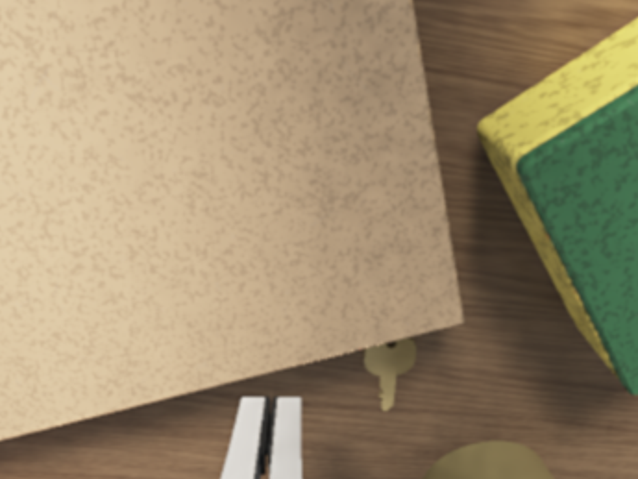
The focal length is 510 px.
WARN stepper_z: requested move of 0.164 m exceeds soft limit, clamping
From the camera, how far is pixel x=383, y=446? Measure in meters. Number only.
0.22
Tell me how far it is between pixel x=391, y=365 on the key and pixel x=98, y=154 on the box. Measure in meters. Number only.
0.126
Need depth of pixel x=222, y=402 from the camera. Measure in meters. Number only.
0.203
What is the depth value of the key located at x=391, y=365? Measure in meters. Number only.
0.193
